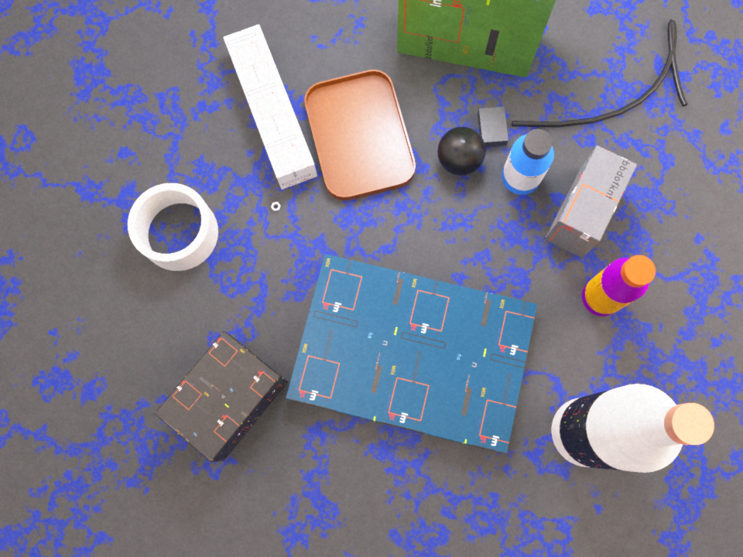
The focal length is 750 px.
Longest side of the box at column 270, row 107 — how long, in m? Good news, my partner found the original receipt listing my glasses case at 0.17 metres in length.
0.2 m.
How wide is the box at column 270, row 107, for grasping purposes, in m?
0.046 m.
